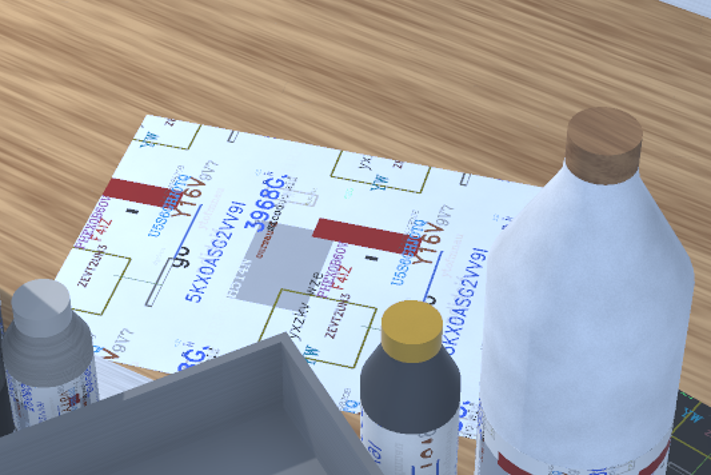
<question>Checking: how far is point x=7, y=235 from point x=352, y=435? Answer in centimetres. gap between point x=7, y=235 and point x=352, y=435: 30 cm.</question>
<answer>30</answer>
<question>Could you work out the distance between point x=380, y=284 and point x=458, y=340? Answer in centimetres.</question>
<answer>6.3</answer>
